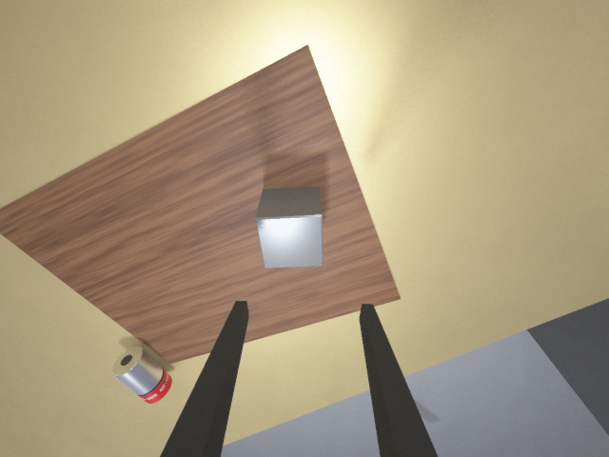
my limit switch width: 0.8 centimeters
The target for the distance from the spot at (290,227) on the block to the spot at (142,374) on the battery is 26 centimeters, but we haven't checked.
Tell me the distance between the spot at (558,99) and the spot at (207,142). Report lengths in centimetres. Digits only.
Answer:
21.6
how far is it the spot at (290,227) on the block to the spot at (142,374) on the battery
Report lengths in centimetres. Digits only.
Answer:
25.4
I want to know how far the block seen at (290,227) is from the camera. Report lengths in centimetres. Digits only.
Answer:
16.6
